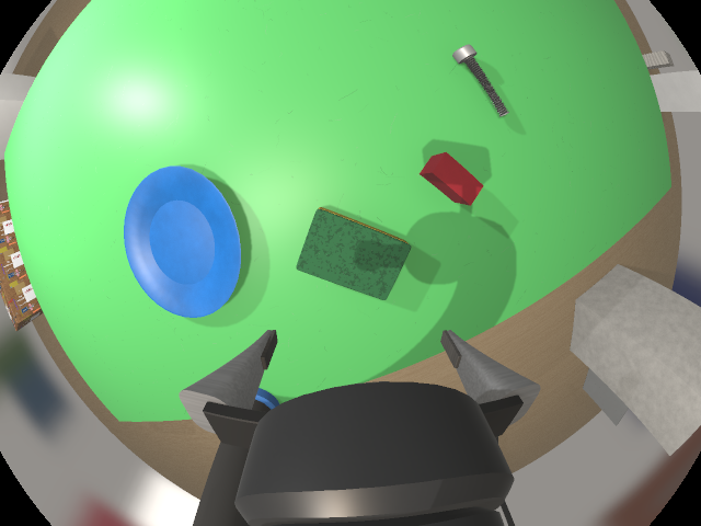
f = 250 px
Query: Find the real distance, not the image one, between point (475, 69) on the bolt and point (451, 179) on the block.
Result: Just about 160 mm.
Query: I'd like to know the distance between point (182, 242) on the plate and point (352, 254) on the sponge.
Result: I get 230 mm.
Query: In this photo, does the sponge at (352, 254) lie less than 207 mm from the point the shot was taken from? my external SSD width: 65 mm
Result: no
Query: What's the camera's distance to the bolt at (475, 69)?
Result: 210 mm.
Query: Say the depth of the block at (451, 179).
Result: About 231 mm.
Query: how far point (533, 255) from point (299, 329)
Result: They're about 367 mm apart.
